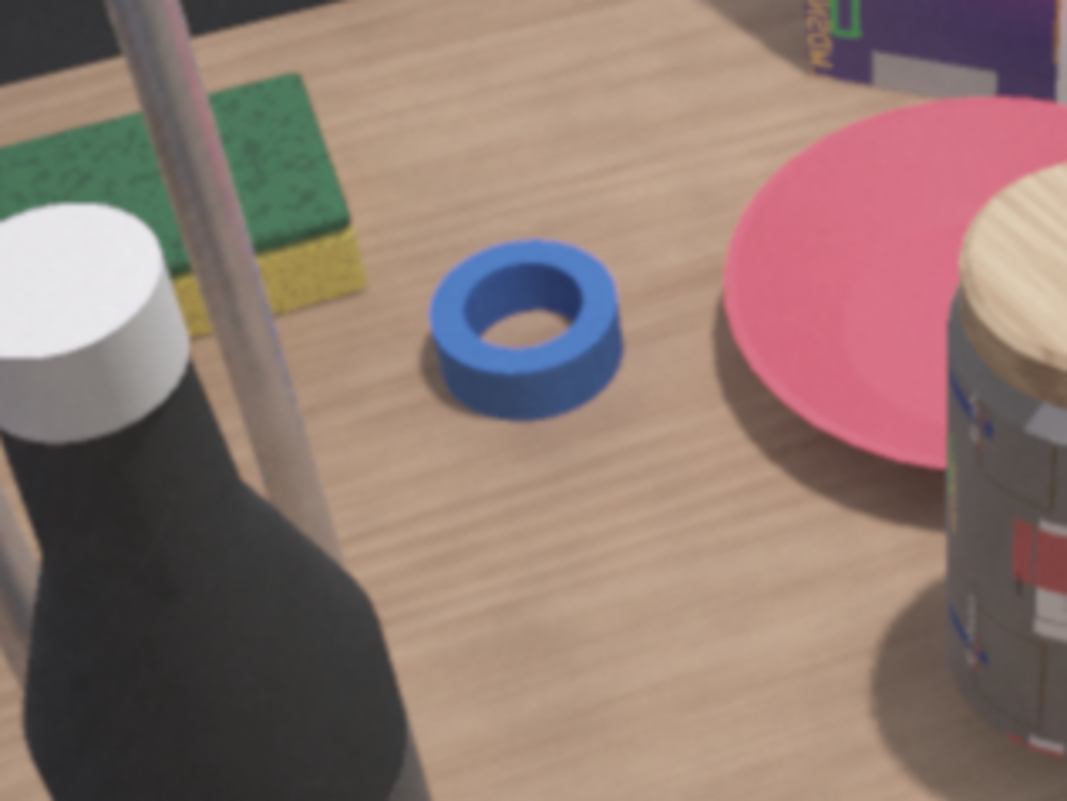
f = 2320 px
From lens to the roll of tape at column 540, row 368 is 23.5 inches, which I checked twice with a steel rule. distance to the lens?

23.5 inches.

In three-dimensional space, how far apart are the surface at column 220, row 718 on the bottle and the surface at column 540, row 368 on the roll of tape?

9.6 inches.

